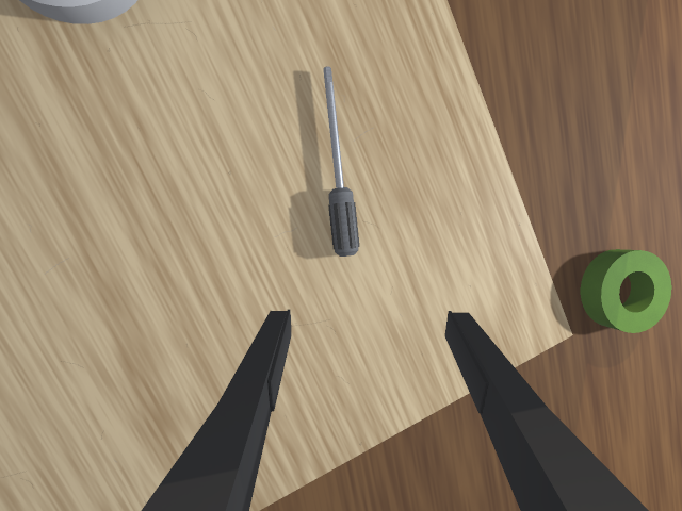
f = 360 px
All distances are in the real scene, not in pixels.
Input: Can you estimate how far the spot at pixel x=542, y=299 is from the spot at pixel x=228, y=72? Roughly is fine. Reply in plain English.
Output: Approximately 0.28 meters.
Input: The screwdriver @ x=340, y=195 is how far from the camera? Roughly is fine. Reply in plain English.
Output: 0.23 meters or so.
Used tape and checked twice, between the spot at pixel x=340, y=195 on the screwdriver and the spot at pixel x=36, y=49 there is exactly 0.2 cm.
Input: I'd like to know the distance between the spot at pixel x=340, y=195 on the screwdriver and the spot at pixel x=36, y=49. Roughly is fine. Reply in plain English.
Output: I think there's been a mix-up: it looks like 0.2 meters, not 0.2 cm.
